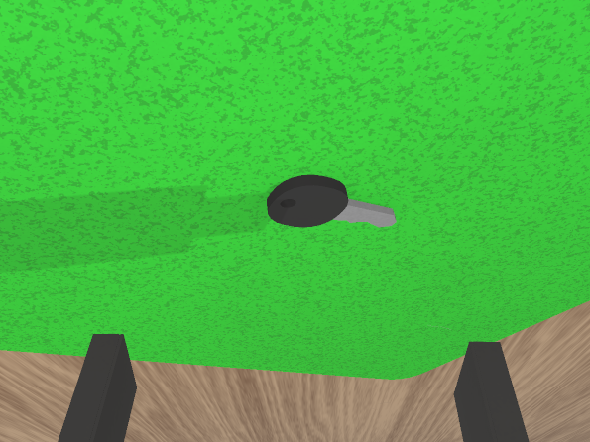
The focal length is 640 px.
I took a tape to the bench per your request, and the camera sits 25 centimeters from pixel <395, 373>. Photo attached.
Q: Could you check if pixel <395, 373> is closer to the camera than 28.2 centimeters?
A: Yes.
